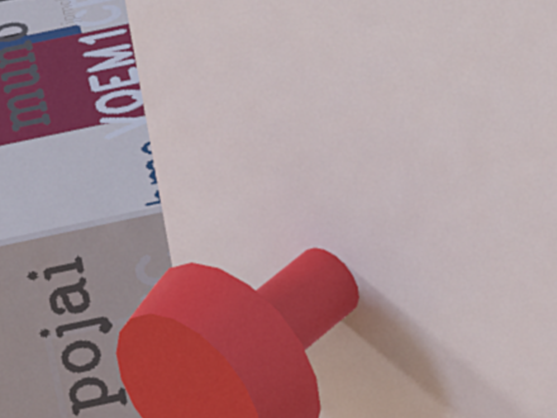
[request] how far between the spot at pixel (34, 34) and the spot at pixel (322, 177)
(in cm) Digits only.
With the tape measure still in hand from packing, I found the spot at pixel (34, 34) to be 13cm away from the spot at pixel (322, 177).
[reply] 13
